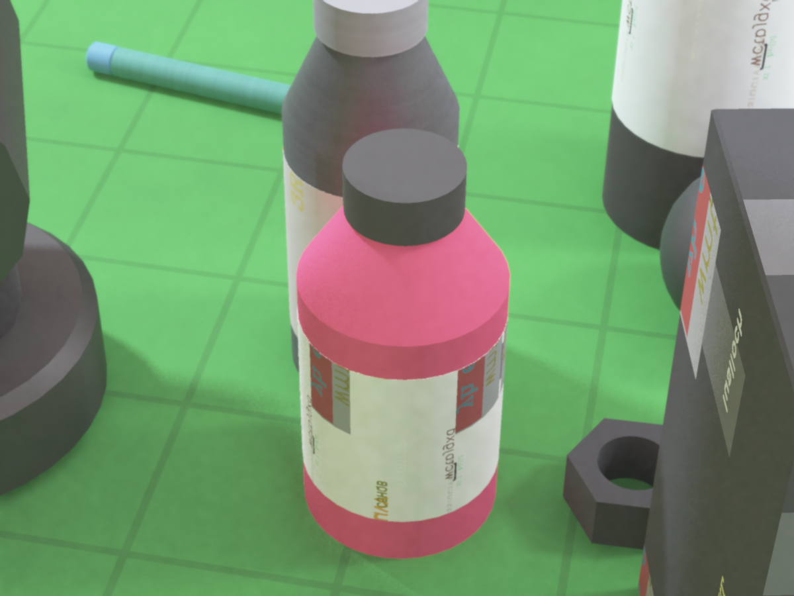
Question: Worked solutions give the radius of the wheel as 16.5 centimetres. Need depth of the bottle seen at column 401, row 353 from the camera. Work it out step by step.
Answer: True size ≈ 5.3 cm
Endpoints: (298, 343), (505, 343)
Size in the image = 505 − 298 = 207 px
Focal length ≈ 1730 px
Distance from the camera = focal length × true size / size in the image = 1730 × 5.3 / 207 = 44.3 cm
